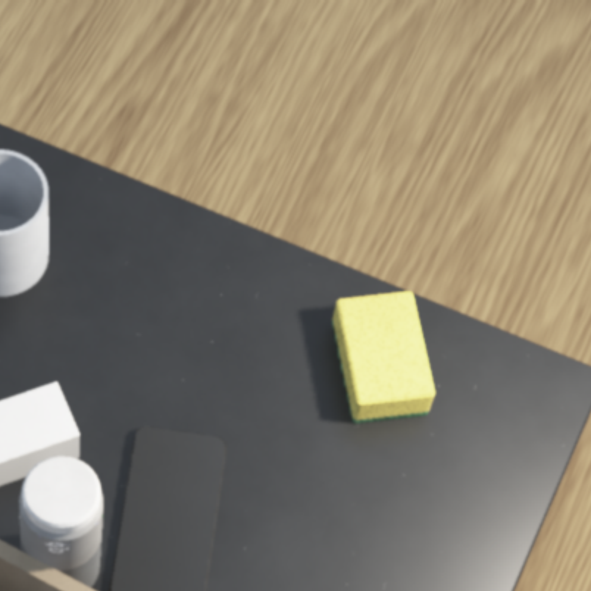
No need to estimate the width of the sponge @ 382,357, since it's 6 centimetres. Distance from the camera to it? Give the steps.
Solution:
Physical span = 6.0 cm (given)
Edge pixels: (342, 365), (424, 349)
Span in pixels = √((424 - 342)² + (365 - 349)²) = 84 px
Focal length ≈ 2230 px
Distance = focal length × physical span / span in pixels = 2230 × 6.0 / 84 = 159.3 cm
